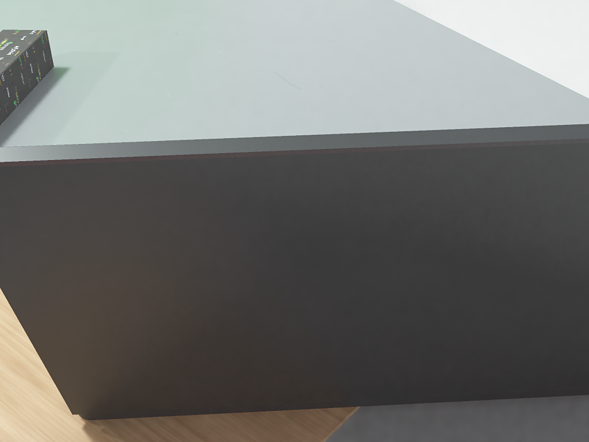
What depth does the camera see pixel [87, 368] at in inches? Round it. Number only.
14
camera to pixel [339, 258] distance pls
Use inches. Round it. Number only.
11
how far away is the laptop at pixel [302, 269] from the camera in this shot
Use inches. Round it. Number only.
12
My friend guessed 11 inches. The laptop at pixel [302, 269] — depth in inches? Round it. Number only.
12
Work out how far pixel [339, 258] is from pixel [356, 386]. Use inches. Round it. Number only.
4
